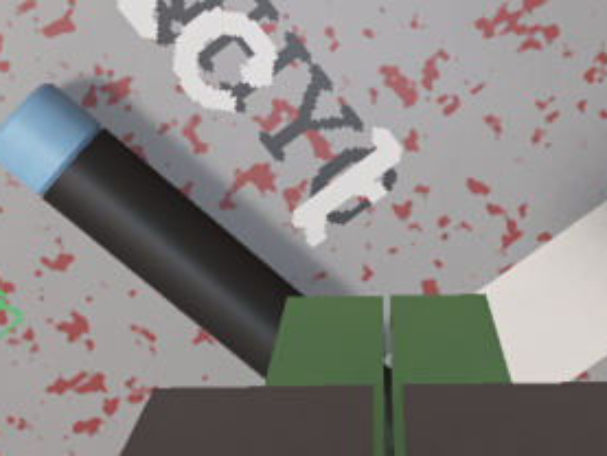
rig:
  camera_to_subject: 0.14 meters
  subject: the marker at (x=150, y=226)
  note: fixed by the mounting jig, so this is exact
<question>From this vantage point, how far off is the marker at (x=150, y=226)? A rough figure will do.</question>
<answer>0.14 meters</answer>
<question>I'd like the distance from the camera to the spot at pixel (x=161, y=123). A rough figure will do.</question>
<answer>0.15 meters</answer>
